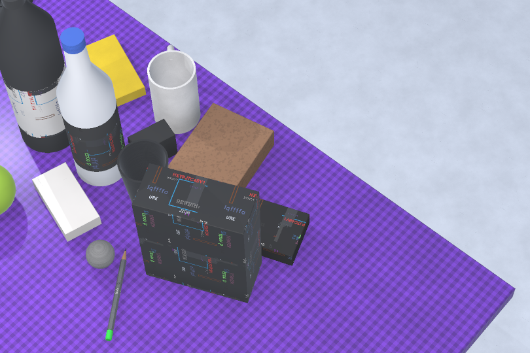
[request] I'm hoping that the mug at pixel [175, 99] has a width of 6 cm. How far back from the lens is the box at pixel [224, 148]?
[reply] About 175 cm.
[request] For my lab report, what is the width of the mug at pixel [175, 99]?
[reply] About 7 cm.
